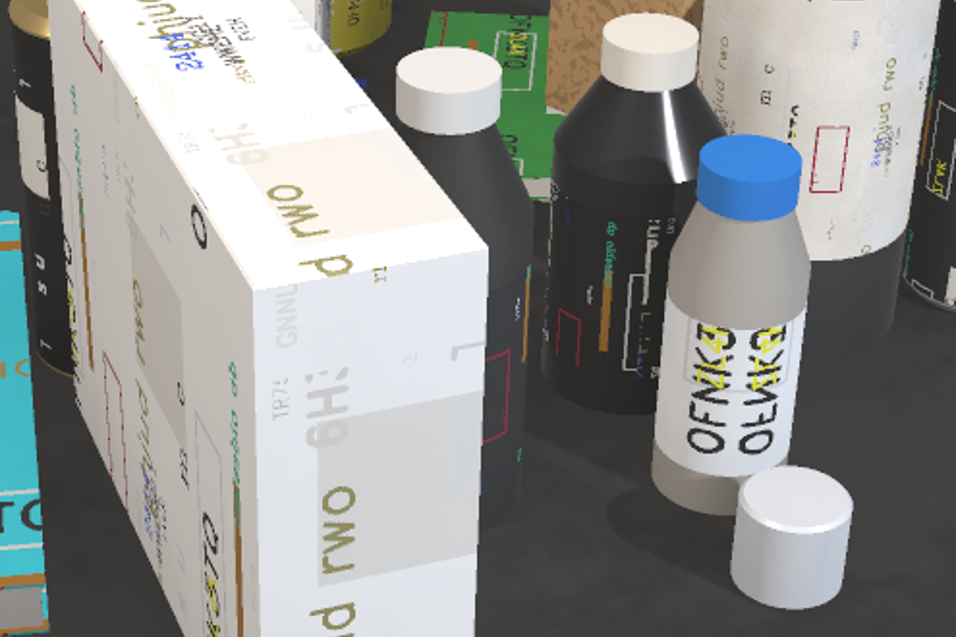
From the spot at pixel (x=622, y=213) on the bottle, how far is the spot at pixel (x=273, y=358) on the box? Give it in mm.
In the real scene, the spot at pixel (x=622, y=213) on the bottle and the spot at pixel (x=273, y=358) on the box are separated by 225 mm, point to point.
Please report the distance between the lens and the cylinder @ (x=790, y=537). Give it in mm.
The camera is separated from the cylinder @ (x=790, y=537) by 696 mm.
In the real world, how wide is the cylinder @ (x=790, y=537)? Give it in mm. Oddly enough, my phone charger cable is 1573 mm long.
The width of the cylinder @ (x=790, y=537) is 32 mm.
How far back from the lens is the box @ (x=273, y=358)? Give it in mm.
The box @ (x=273, y=358) is at a depth of 564 mm.
